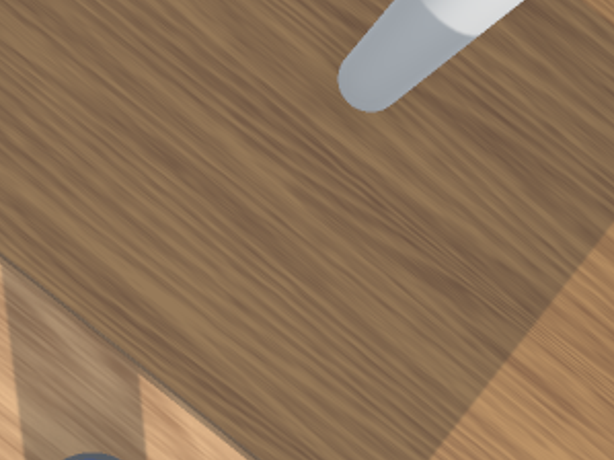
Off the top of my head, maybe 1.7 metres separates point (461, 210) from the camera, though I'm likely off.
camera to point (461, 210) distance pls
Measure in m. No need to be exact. 1.19
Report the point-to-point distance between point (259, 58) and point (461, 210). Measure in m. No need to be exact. 0.35
